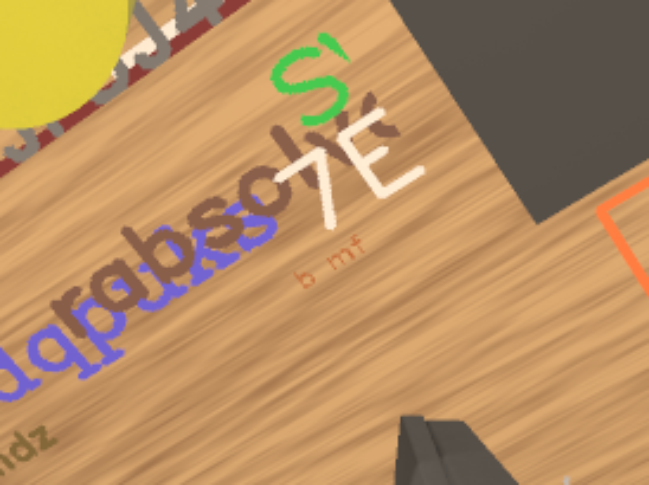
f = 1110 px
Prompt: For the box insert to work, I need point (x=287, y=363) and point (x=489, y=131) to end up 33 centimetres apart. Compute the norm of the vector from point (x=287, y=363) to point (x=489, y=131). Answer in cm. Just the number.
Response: 6.6

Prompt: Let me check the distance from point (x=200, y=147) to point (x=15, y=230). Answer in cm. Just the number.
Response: 4.3

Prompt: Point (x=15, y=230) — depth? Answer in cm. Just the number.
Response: 22.7

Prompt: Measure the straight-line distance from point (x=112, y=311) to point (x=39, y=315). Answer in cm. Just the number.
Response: 1.6

